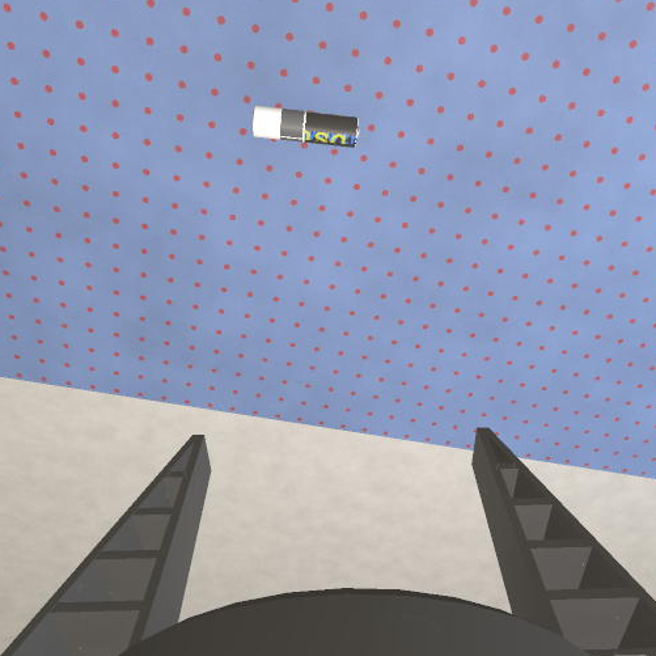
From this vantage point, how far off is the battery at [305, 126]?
Roughly 272 millimeters
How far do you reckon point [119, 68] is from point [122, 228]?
Roughly 83 millimeters
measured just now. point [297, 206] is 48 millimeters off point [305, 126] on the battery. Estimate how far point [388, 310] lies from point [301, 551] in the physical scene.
Roughly 1608 millimeters
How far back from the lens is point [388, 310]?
Roughly 346 millimeters
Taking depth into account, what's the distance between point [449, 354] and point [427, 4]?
Roughly 197 millimeters
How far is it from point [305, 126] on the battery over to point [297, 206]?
48 millimeters
